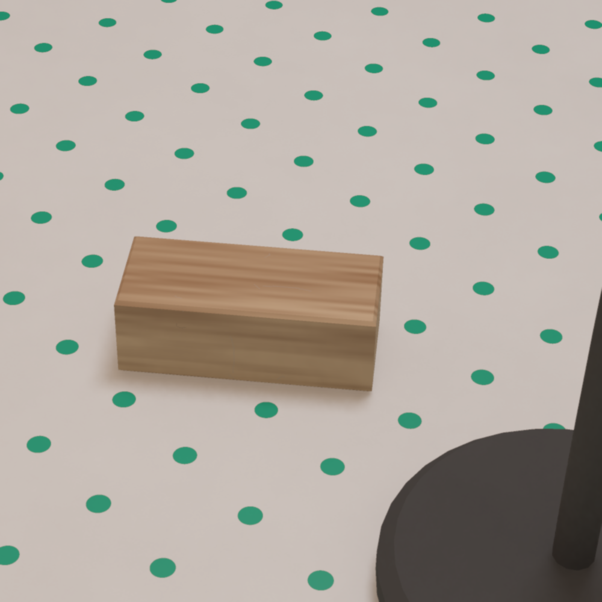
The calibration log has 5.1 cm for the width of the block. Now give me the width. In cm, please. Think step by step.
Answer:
True span ≈ 5.1 cm, as given
Answer: 5.1 cm
